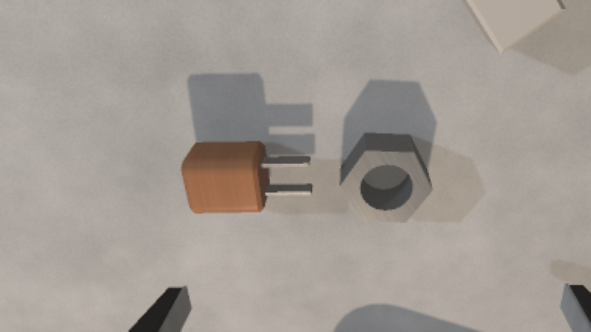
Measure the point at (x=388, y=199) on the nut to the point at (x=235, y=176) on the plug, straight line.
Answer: roughly 63 mm
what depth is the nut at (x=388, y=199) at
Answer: roughly 204 mm
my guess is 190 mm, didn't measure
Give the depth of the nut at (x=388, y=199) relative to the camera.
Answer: roughly 204 mm
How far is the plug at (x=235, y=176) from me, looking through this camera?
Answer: roughly 190 mm
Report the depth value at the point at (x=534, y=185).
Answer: roughly 203 mm
